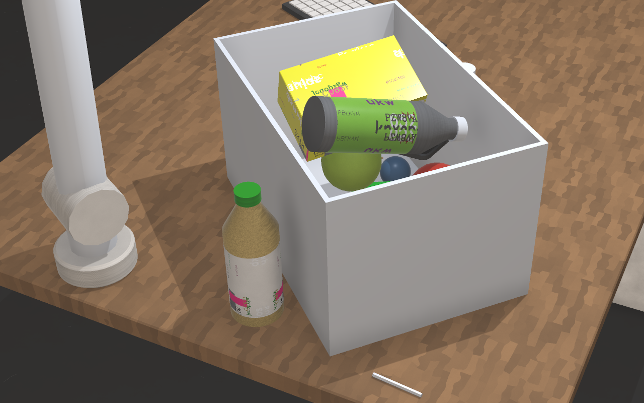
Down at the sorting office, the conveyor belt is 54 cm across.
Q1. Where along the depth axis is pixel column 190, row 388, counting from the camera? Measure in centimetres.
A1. Approx. 229.7 cm.

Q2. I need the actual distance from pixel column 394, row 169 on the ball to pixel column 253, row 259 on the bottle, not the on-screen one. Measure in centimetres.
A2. Approx. 31.8 cm.

